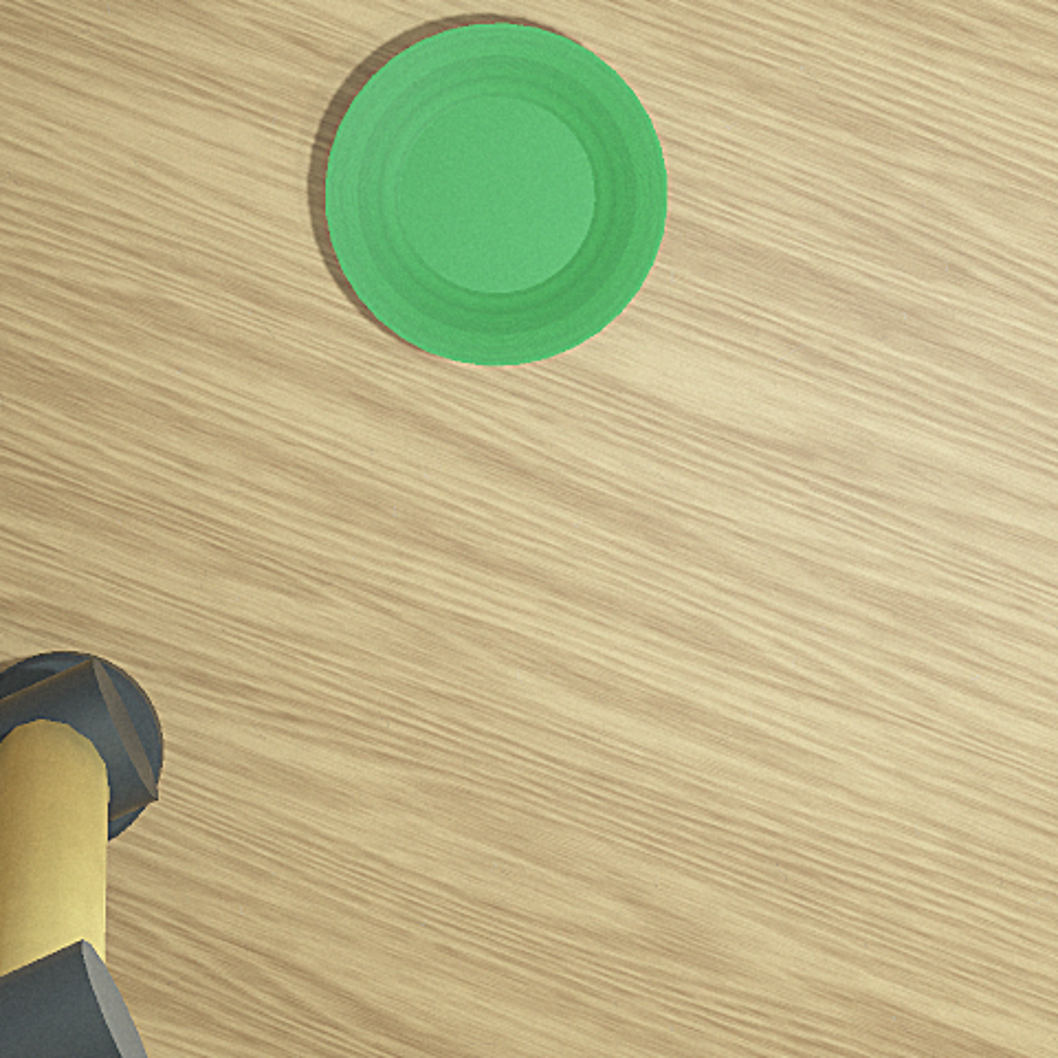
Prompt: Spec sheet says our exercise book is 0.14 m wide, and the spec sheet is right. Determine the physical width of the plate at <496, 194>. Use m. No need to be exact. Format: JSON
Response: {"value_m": 0.2}

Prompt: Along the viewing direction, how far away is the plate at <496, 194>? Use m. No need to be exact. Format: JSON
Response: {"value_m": 3.4}

